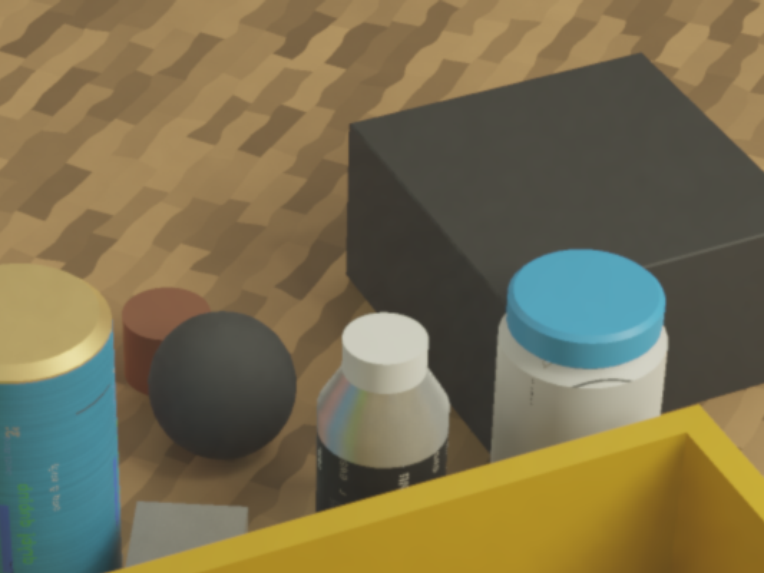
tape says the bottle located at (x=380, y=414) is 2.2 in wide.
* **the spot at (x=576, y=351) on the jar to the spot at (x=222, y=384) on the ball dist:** 6.7 in.
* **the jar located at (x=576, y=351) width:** 2.8 in.
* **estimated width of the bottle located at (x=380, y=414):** 2.2 in.
